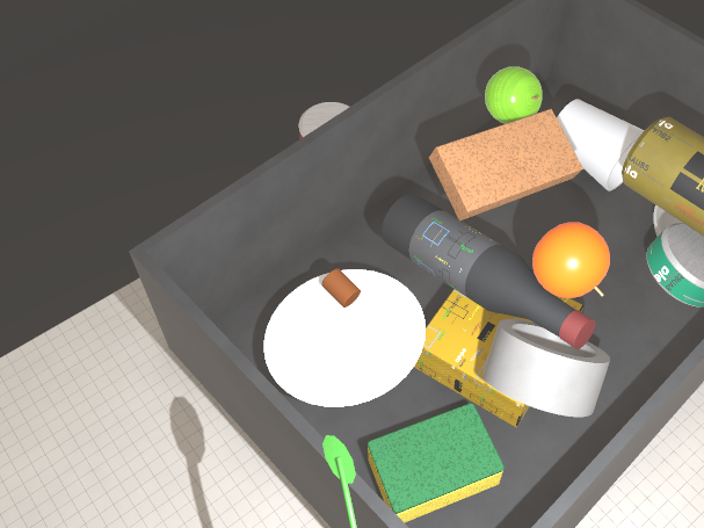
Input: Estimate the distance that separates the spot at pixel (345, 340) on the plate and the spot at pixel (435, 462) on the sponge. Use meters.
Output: I get 0.154 m.
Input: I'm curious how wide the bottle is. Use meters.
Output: I'd put it at 0.058 m.
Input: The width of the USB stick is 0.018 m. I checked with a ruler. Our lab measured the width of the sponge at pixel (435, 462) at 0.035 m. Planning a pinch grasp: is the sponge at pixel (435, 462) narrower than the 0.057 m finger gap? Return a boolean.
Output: true
